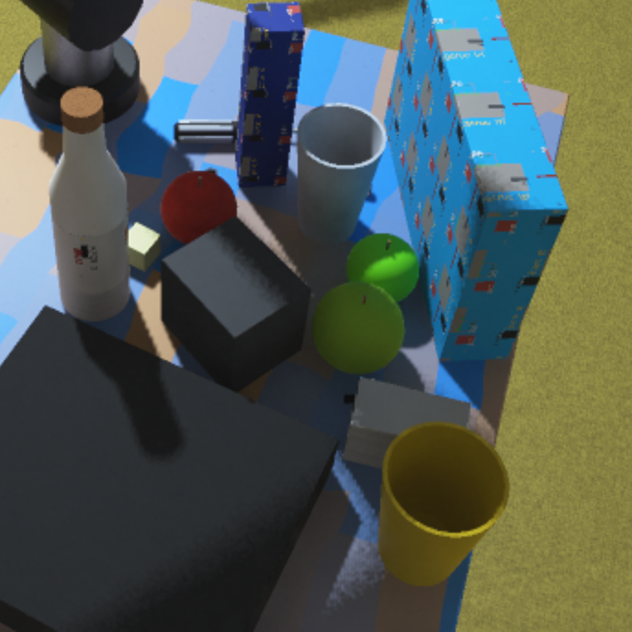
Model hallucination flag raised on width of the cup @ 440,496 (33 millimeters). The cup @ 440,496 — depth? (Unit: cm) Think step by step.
True size: about 8.2 cm
Opposite edges: (380, 500), (503, 508)
Size in the image = sqrt((503 - 380)^2 + (508 - 500)^2) = 123 px
Focal length: about 1180 px
Distance from the camera = focal length * true size / size in the image = 1180 * 8.2 / 123 = 78.7 cm
